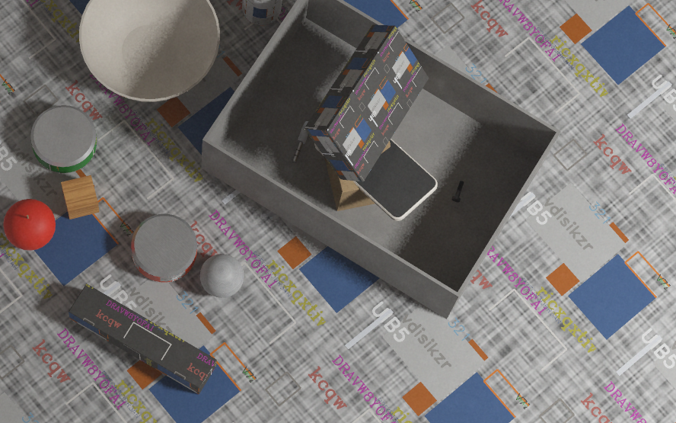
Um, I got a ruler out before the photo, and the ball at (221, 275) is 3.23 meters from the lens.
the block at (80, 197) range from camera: 3.27 meters
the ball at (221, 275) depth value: 3.23 meters
